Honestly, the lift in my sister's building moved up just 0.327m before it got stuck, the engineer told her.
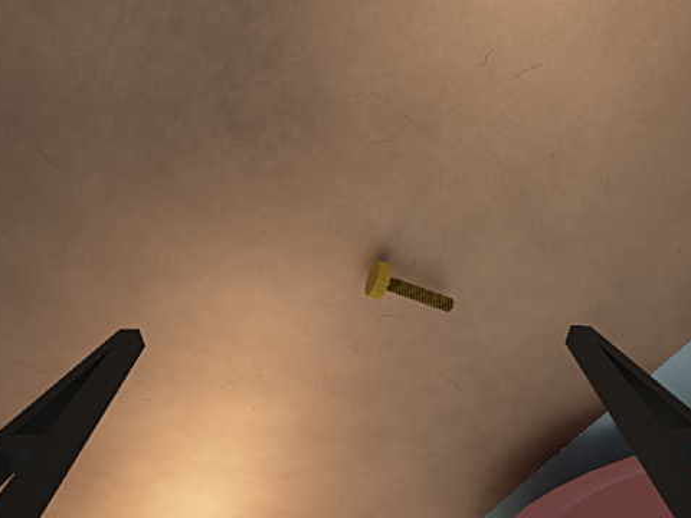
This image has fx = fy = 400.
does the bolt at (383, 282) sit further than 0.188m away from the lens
no
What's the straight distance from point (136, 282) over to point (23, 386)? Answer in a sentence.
That's roughly 0.075m.
